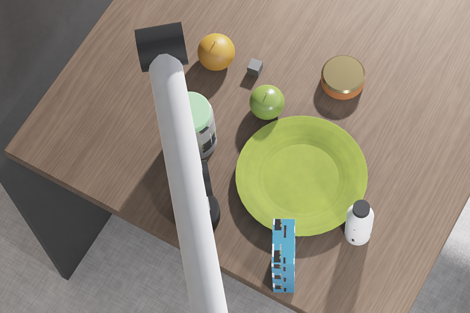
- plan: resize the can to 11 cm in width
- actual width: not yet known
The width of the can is 8 cm.
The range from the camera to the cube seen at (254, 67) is 203 cm.
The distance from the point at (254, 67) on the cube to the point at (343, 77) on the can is 17 cm.
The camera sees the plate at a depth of 195 cm.
